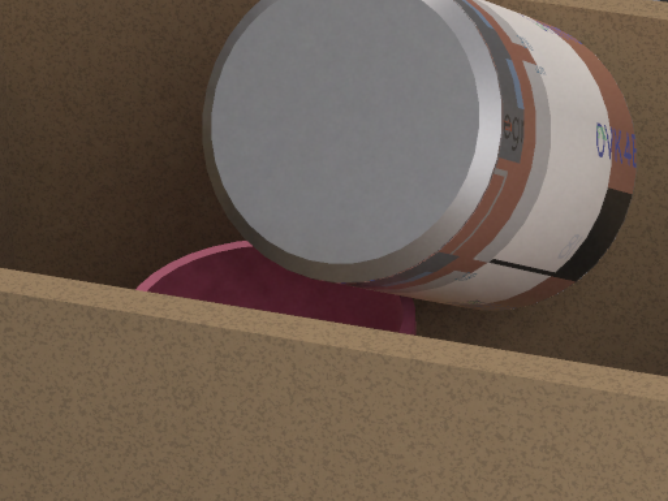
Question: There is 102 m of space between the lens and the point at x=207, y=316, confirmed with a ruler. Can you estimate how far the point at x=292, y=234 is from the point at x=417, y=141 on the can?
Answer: 3.7 cm.

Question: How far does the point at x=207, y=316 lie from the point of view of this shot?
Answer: 102 m can't be right. It looks like about 102 cm.

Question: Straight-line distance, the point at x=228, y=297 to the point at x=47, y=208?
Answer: 8.1 cm.

